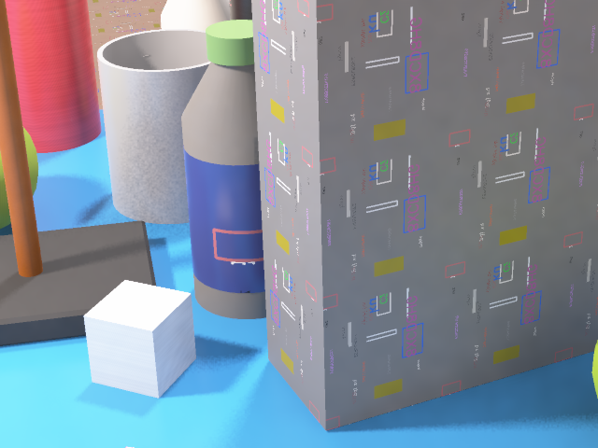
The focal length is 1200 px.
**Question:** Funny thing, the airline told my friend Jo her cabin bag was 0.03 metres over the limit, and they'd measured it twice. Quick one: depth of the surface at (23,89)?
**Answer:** The camera is 0.777 metres from the surface at (23,89).

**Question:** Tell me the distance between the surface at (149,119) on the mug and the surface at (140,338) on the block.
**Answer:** I'd say 0.178 metres.

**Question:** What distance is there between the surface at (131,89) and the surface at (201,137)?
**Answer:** Around 0.118 metres.

